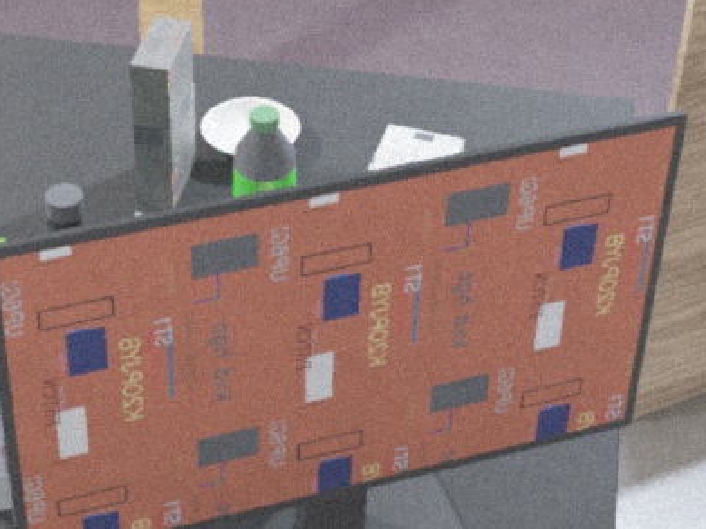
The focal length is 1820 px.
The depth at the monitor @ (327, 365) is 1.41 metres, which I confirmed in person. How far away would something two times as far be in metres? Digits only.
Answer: 2.82
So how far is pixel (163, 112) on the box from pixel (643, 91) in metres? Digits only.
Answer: 2.01
